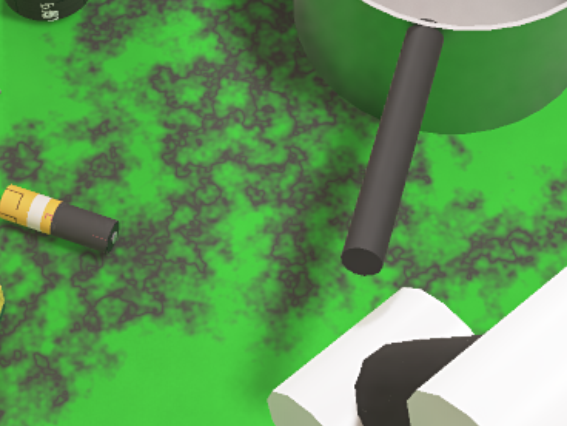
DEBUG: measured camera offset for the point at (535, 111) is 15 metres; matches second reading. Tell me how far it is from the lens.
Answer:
That 15 metres doesn't fit this picture. I'd estimate 1.105 metres.
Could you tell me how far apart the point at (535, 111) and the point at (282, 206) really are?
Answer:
0.171 metres
